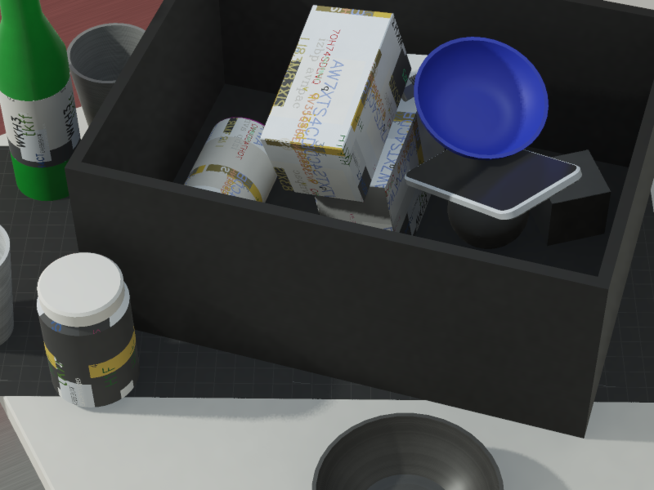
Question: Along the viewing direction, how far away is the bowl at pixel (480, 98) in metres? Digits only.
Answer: 1.38

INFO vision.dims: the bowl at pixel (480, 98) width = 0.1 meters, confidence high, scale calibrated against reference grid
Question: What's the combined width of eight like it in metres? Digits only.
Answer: 0.8

